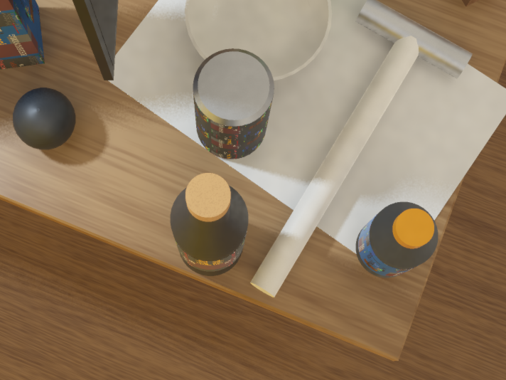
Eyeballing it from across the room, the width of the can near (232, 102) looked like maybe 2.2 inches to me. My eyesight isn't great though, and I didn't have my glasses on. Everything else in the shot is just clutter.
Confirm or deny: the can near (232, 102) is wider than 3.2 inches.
no

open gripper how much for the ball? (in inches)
~2.2 inches

